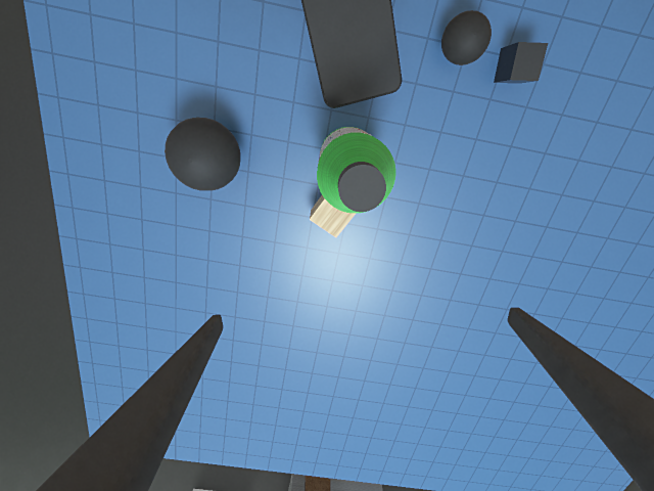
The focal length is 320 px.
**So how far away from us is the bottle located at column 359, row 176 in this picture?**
19.7 cm

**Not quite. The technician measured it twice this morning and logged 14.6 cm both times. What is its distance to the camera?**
14.6 cm

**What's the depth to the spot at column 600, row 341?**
31.7 cm

